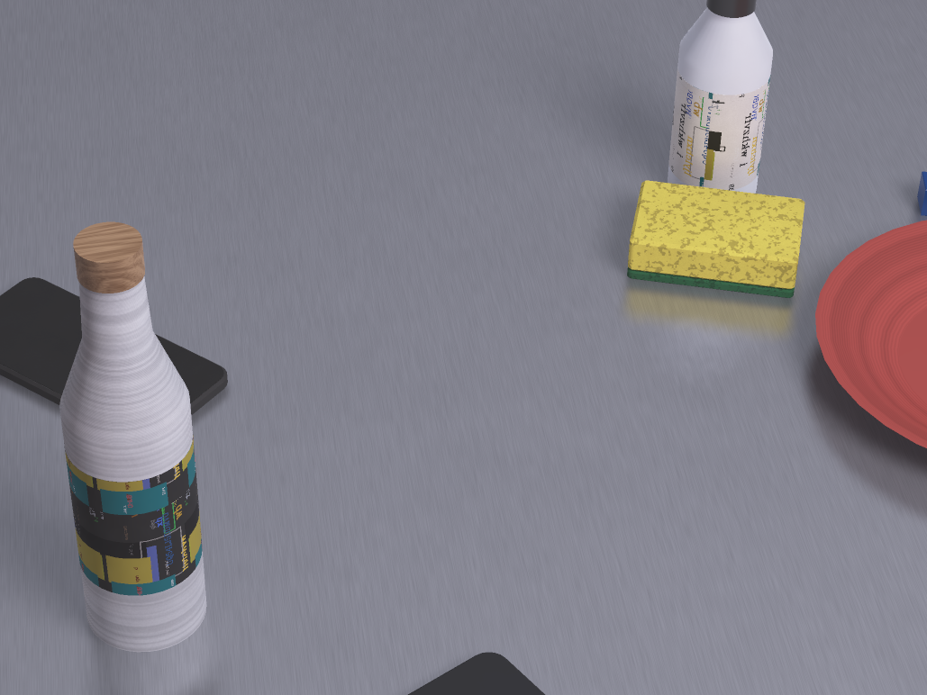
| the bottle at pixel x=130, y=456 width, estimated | 5.9cm |
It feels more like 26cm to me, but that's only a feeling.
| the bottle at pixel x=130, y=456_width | 5.9cm |
